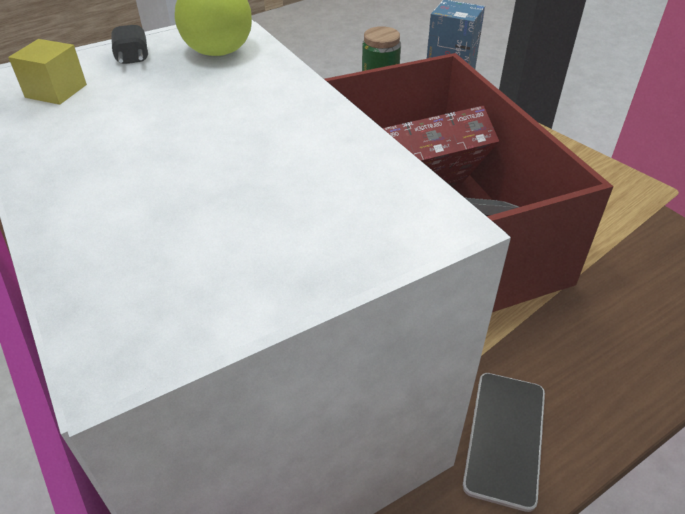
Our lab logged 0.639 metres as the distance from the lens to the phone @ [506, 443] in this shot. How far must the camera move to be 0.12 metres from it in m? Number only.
0.519
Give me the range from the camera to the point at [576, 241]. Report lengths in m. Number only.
0.745
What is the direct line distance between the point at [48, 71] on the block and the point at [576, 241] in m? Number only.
0.602
